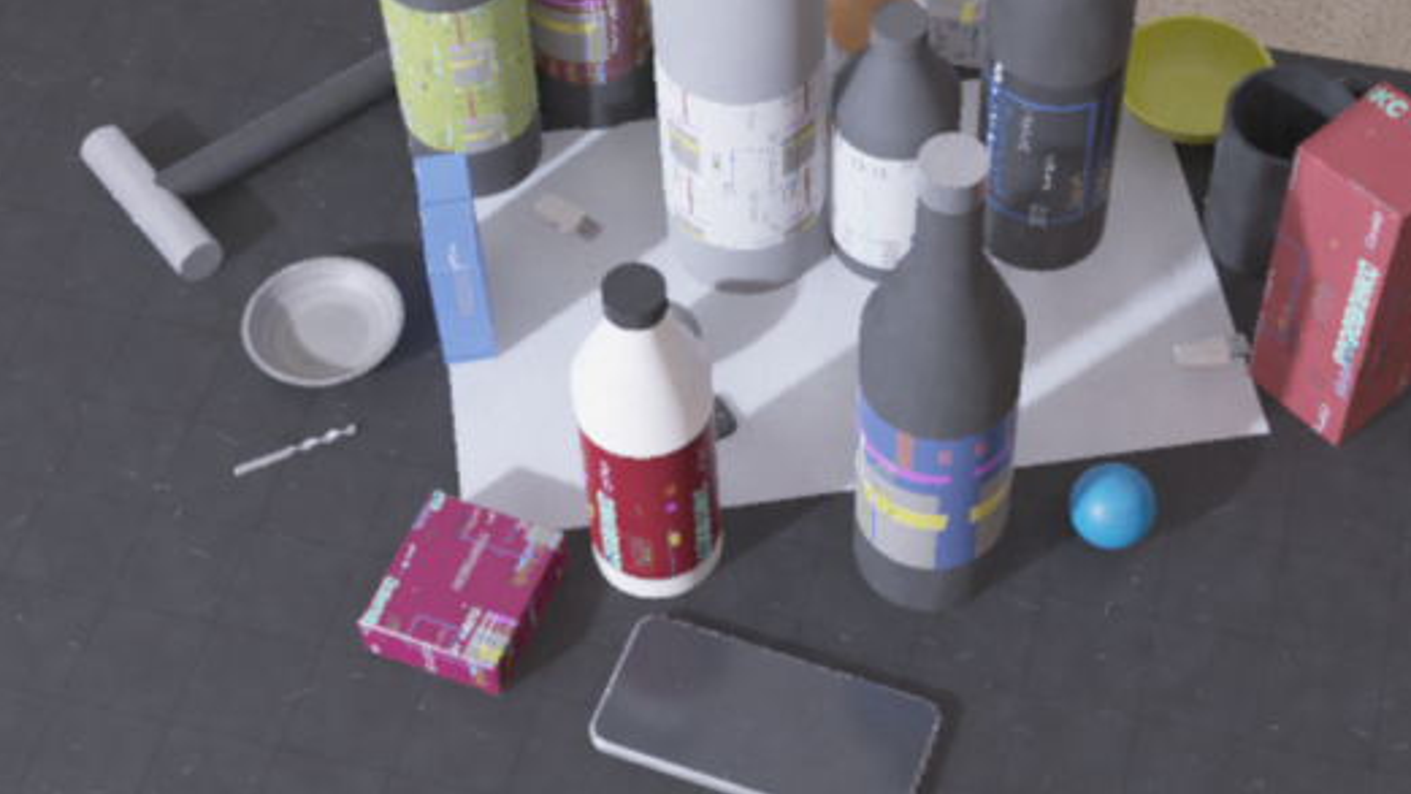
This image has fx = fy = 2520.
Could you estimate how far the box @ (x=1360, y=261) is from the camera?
1.21 meters
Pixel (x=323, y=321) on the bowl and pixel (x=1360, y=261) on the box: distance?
0.55 meters
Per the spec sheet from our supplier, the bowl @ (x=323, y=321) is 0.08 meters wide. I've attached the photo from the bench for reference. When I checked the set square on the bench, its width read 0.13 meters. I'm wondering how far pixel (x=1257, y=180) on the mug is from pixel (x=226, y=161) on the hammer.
0.54 meters
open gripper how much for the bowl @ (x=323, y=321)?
0.08 meters
